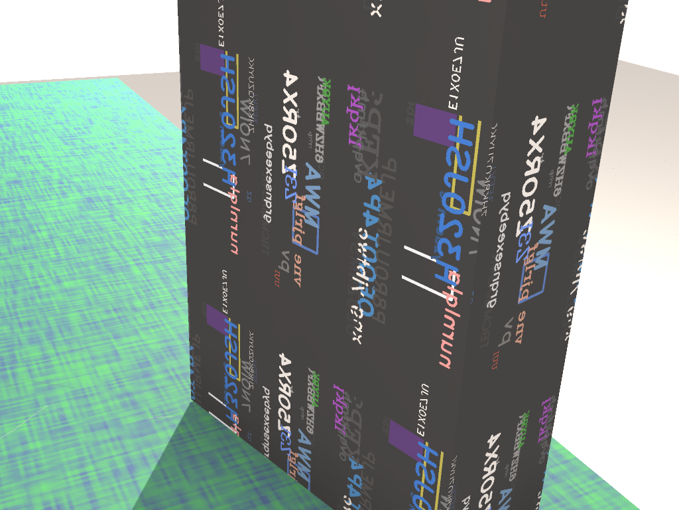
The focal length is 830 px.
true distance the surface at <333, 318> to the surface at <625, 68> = 5677 millimeters
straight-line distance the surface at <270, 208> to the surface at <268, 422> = 93 millimeters
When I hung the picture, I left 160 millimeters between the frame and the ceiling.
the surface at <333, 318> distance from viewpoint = 292 millimeters
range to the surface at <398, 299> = 265 millimeters
